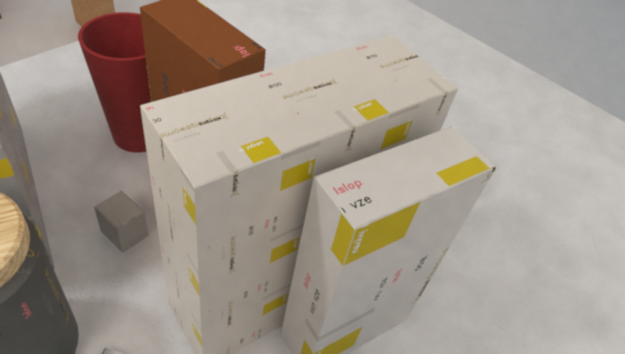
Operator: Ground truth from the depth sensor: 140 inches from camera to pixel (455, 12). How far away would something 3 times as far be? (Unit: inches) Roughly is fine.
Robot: 420
